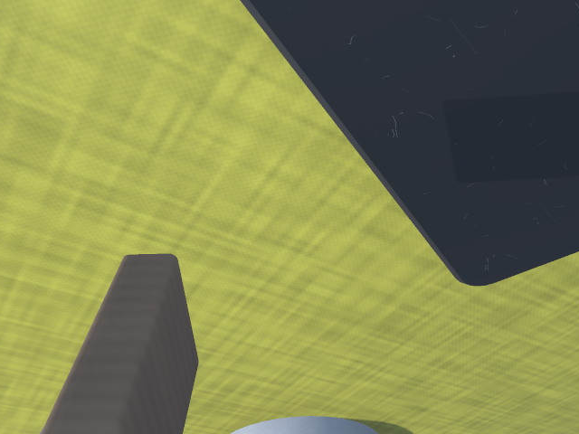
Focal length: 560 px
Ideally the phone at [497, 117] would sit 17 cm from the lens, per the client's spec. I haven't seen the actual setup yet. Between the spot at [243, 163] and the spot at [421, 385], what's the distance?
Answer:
The segment joining the spot at [243, 163] and the spot at [421, 385] has a length of 15.5 cm.
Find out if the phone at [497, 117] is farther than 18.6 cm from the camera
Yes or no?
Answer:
No
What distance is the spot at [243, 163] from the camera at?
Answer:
Along the camera's viewing axis, the spot at [243, 163] is 14.9 cm out.
